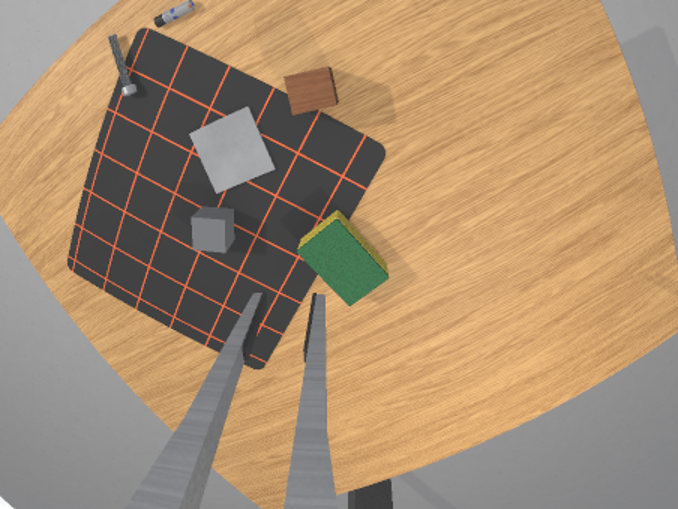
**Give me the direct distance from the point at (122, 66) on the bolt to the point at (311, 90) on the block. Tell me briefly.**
roughly 24.5 cm

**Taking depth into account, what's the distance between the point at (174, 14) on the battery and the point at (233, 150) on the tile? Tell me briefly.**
Close to 17.9 cm.

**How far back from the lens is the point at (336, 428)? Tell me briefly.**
Roughly 66.3 cm from the viewpoint.

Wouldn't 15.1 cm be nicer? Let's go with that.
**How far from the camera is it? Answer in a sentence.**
That's 66.3 cm.

